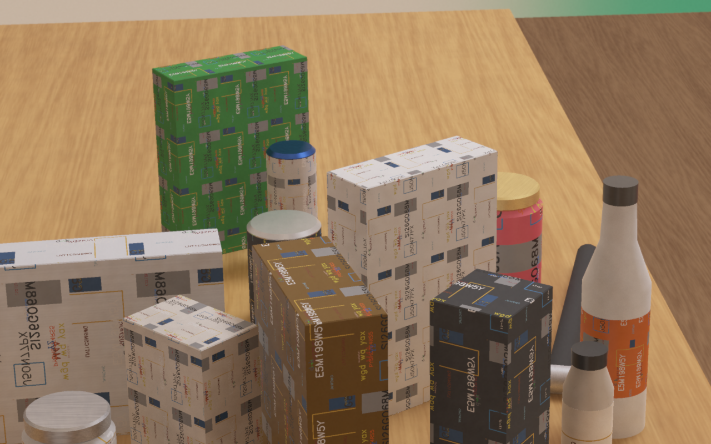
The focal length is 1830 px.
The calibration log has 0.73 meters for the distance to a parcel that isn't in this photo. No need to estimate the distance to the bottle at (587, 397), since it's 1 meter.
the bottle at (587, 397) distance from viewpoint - 1 meter
